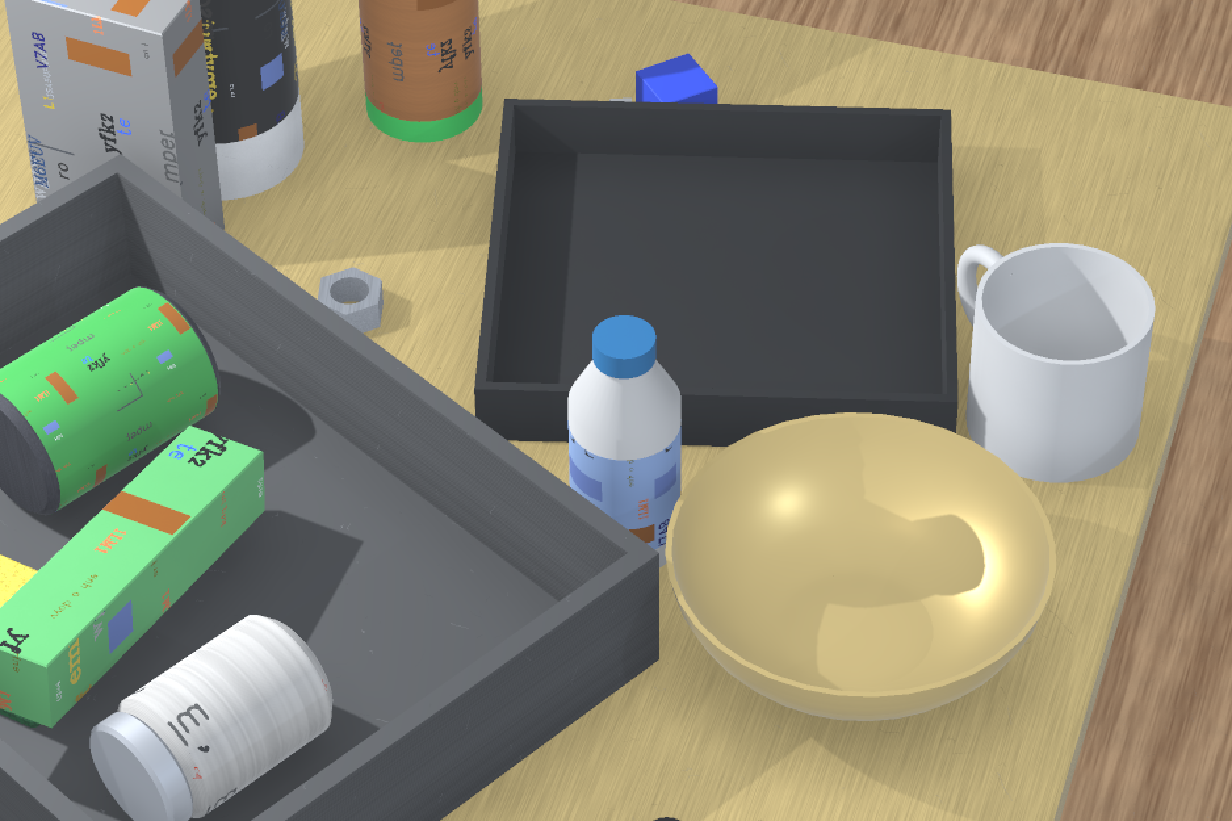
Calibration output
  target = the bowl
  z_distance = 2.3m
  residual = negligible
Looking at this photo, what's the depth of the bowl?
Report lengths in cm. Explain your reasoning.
Depth ≈ 230.0 cm, as given
No estimate is needed, so the answer is 230.0 cm.
